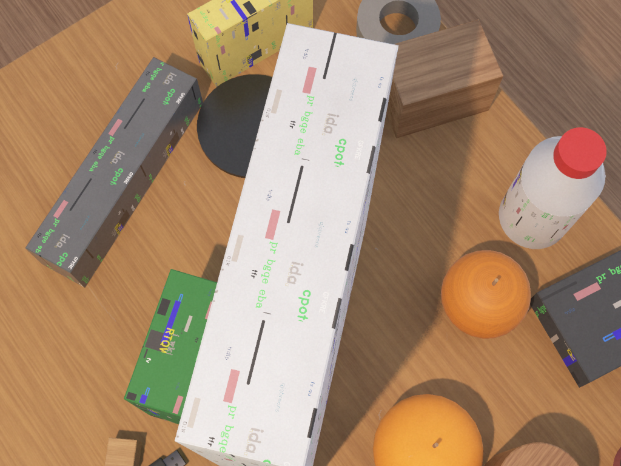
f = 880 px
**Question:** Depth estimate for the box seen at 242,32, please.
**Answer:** Estimated at 660 mm.

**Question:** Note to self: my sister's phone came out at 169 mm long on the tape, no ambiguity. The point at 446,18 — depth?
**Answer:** Estimated at 1660 mm.

